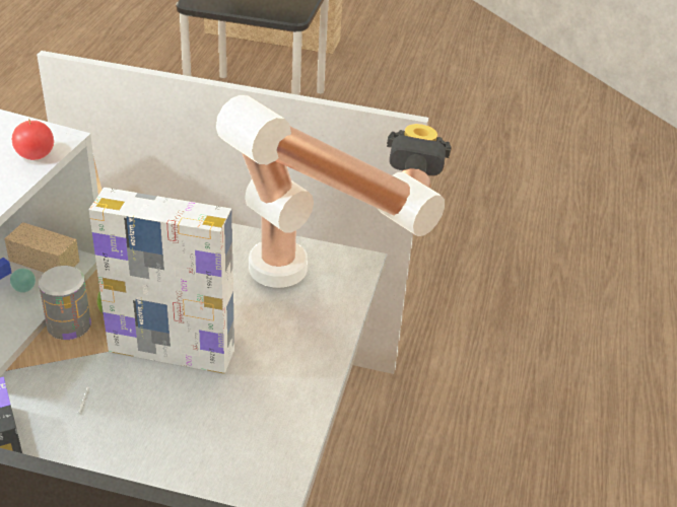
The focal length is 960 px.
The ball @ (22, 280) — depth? 1.67 m from the camera.
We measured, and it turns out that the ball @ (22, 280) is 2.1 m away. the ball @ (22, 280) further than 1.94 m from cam Yes.
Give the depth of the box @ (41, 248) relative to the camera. 2.15 m.
